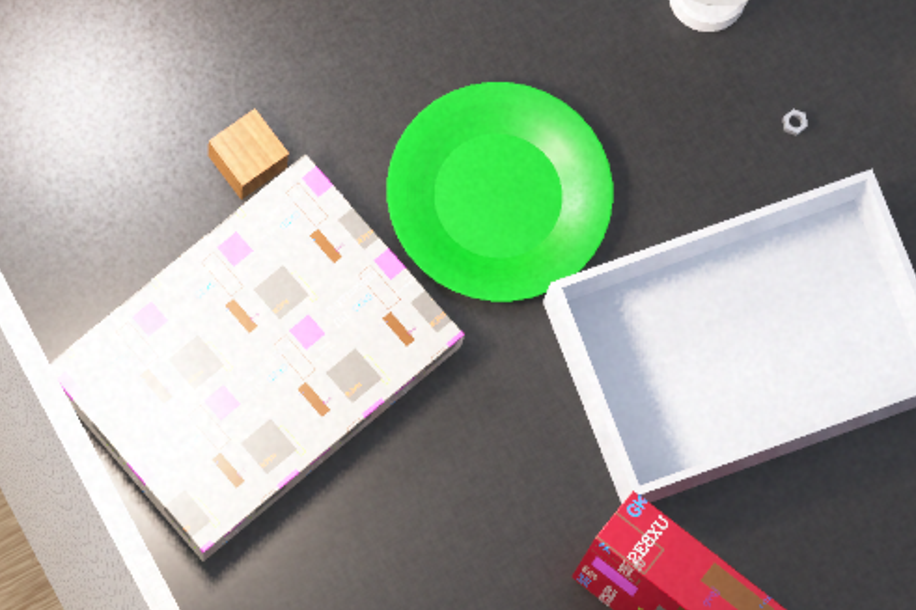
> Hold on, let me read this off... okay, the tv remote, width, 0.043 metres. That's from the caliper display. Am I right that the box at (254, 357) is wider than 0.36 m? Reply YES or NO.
NO
